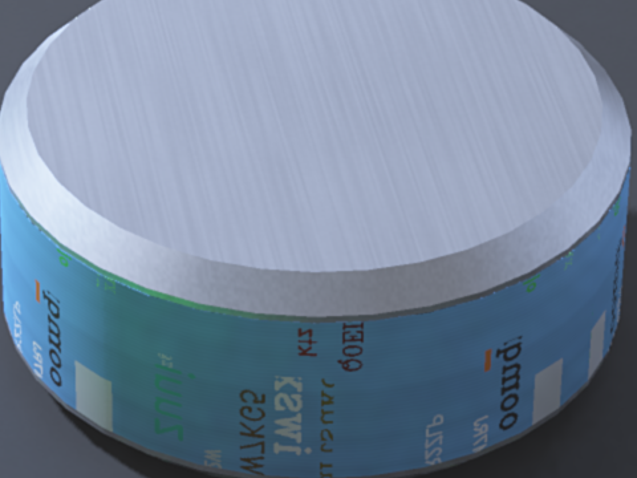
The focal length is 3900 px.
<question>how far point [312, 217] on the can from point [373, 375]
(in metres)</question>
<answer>around 0.022 meters</answer>
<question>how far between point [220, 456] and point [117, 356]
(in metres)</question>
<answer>around 0.019 meters</answer>
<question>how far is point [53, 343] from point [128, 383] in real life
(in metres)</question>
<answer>around 0.014 meters</answer>
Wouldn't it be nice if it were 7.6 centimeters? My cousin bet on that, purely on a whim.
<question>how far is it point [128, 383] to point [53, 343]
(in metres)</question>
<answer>around 0.014 meters</answer>
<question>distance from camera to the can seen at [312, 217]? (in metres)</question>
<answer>around 0.499 meters</answer>
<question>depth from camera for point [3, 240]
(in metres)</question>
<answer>around 0.523 meters</answer>
